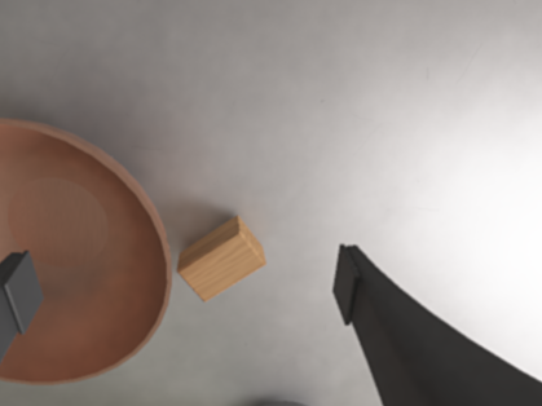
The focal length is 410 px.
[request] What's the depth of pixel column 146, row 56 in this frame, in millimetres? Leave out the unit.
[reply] 264
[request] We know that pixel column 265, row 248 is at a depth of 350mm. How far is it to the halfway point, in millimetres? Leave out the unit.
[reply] 175
